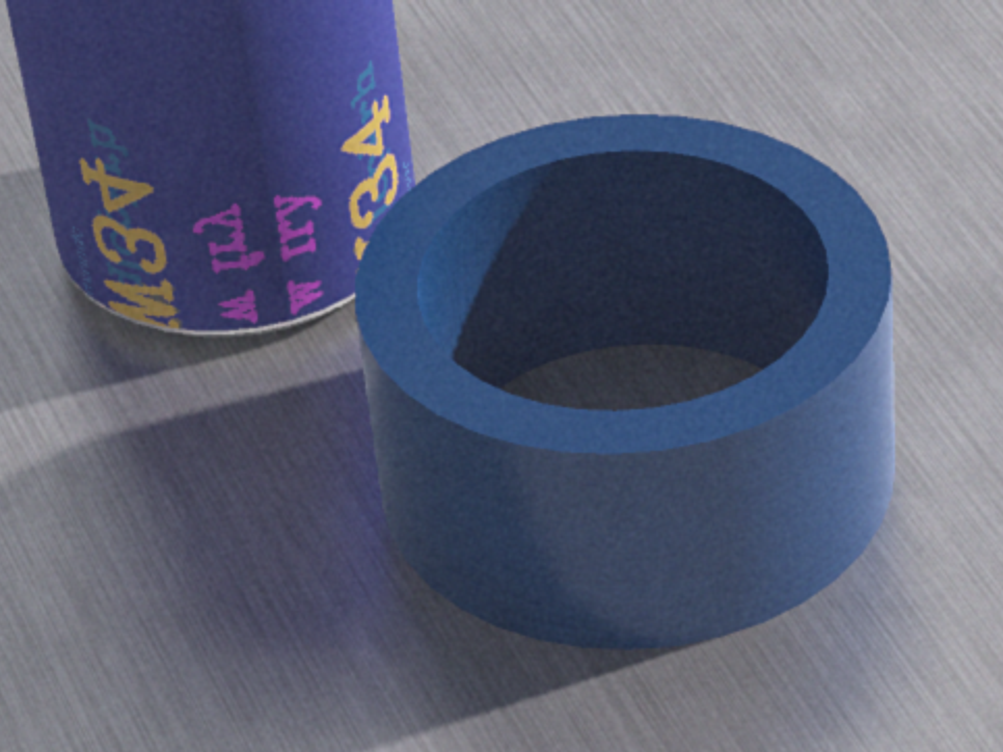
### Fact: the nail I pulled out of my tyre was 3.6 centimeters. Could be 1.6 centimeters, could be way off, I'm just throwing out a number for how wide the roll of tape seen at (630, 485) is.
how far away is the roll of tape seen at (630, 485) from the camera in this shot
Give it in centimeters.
70.3

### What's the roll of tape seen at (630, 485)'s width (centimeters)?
9.6

